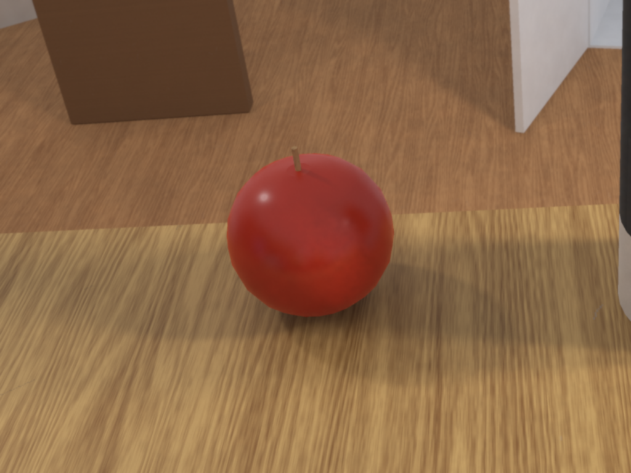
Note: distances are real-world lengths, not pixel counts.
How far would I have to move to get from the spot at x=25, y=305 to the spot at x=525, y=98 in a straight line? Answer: About 1321 mm, straight-line.
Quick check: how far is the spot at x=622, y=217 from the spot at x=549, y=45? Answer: Roughly 1405 mm in a straight line.
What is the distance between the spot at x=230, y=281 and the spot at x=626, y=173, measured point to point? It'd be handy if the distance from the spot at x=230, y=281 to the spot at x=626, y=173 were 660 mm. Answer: About 182 mm.
